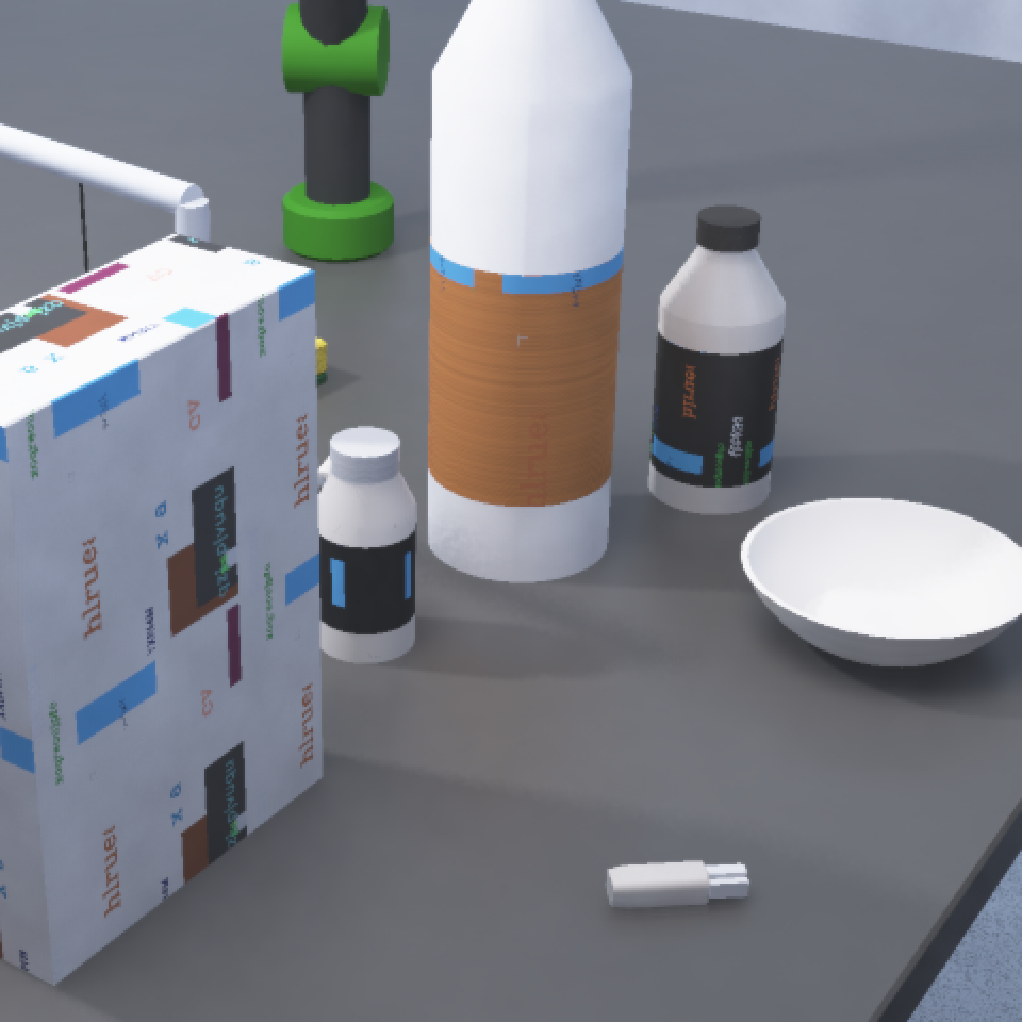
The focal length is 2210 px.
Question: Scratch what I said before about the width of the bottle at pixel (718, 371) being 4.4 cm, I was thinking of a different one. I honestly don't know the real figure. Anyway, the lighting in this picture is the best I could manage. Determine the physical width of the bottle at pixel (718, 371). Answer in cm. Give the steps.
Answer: Distance from the camera: about 108.1 cm
Edge pixels: (657, 354), (780, 365)
Size in pixels = sqrt((780 - 657)^2 + (365 - 354)^2) = 123 px
Actual size = distance from the camera * size in pixels / focal length = 108.1 * 123 / 2210 = 6.0 cm
